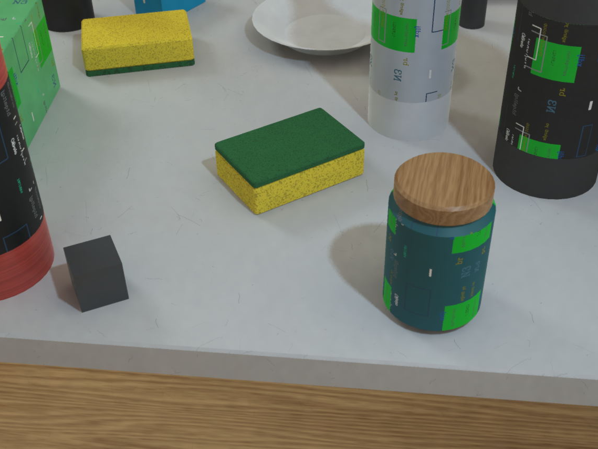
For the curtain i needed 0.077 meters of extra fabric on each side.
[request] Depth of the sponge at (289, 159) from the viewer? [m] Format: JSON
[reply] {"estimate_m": 0.689}
